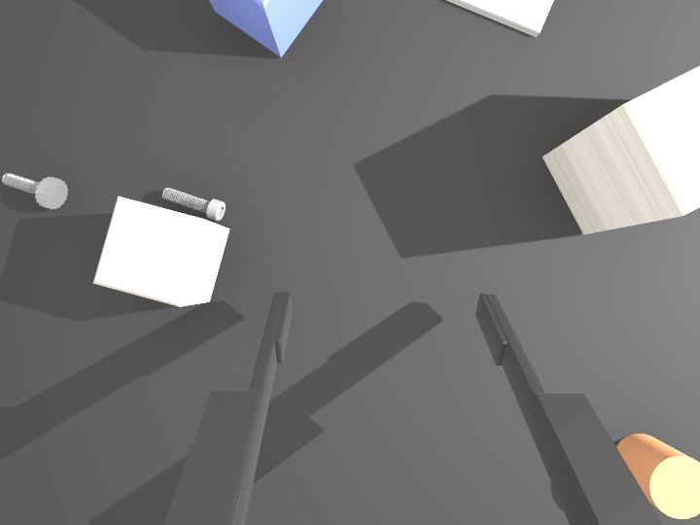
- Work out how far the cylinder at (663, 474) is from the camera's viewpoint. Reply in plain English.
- The camera depth at the cylinder at (663, 474) is 16.8 cm.
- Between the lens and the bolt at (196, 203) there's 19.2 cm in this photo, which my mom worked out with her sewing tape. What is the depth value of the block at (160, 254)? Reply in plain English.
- In camera coordinates, the block at (160, 254) has a depth of 16.3 cm.
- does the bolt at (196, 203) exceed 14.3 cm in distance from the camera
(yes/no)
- Yes.
